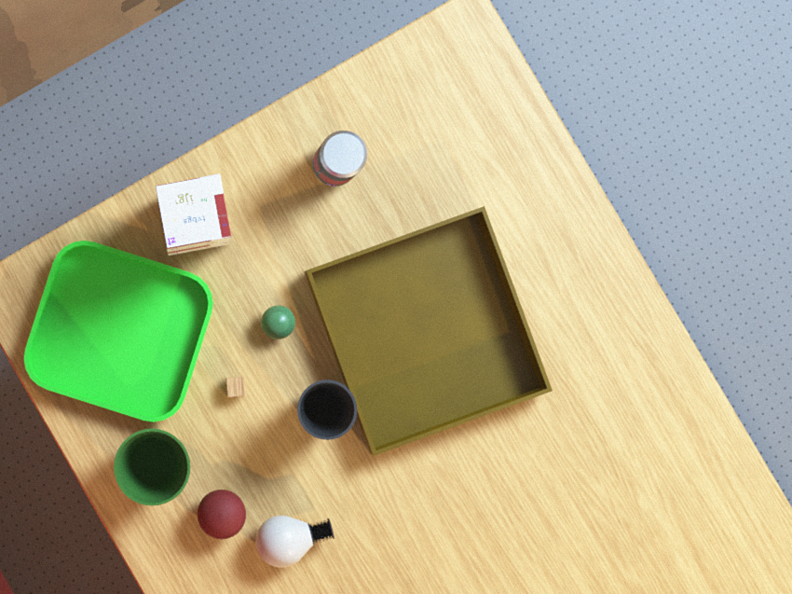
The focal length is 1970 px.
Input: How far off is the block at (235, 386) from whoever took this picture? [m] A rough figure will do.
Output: 2.3
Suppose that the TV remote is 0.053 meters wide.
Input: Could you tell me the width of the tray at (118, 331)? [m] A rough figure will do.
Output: 0.2
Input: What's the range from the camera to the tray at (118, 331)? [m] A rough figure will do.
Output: 2.3
